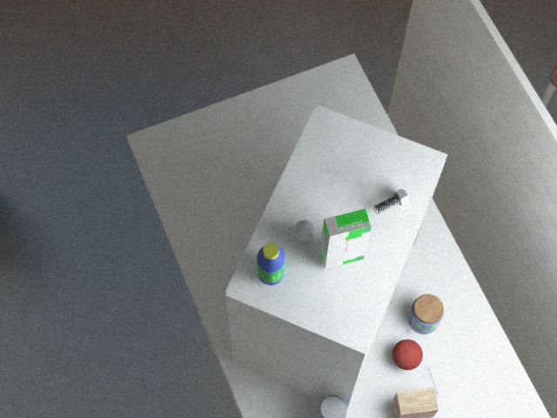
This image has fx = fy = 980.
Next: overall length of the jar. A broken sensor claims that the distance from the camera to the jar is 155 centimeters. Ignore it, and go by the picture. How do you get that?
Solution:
Distance from the camera ~ 243.9 cm
Opposite edges: (416, 332), (435, 295)
Apparent size = sqrt((435 - 416)**2 + (332 - 295)**2) = 42 px
Physical size = distance from the camera * apparent size / focal length = 243.9 * 42 / 980 = 10.5 cm
